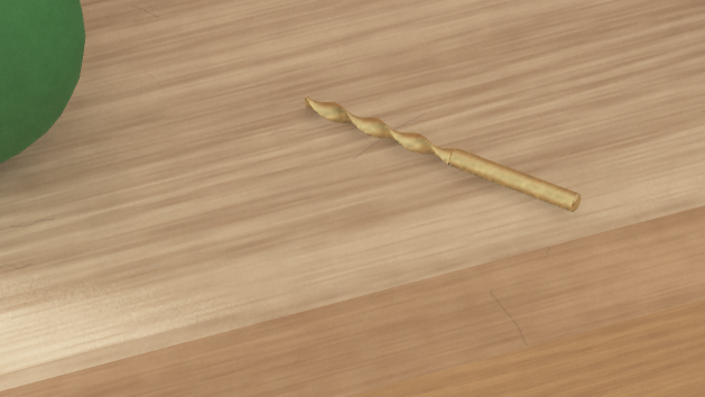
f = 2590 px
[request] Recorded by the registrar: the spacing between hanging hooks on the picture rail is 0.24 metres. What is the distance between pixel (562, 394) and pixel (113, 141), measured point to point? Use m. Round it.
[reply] approx. 1.16 metres
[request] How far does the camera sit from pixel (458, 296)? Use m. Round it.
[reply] approx. 0.48 metres
